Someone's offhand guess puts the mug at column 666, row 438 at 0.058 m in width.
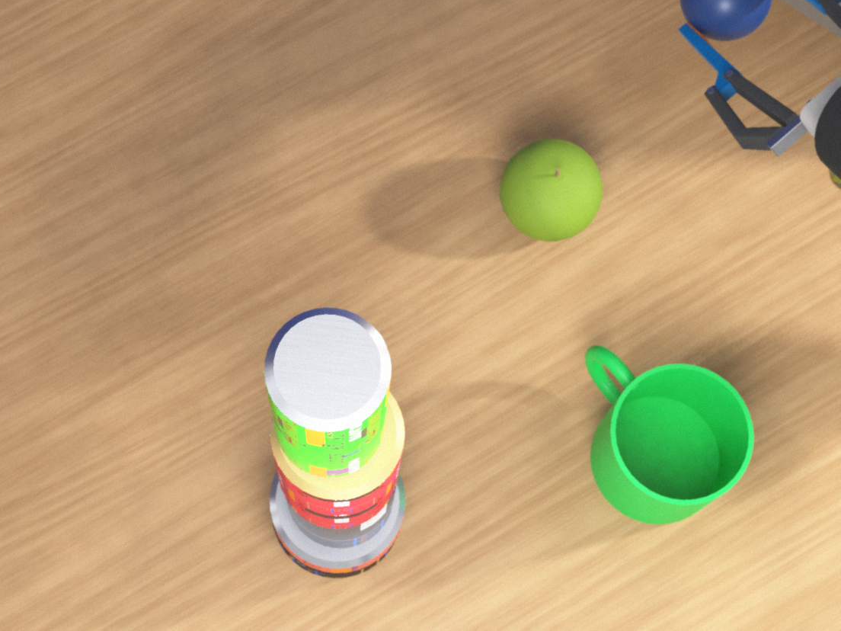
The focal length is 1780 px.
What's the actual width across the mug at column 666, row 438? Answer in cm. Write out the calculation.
Depth: about 112.3 cm
Endpoints: (593, 436), (752, 428)
Apparent size = sqrt((752 - 593)^2 + (436 - 428)^2) = 159 px
Physical size = depth * apparent size / focal length = 112.3 * 159 / 1780 = 10.0 cm
